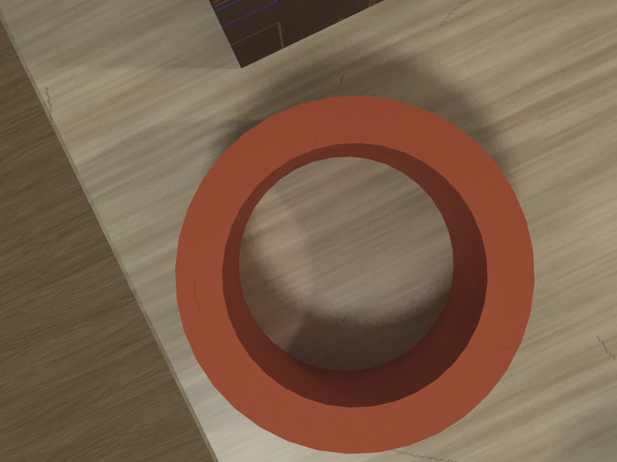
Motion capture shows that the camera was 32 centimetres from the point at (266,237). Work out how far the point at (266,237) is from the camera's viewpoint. 32 centimetres
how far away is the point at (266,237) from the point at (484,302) 10.6 centimetres
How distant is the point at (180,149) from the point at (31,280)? 109.7 centimetres
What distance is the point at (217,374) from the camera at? 26 centimetres
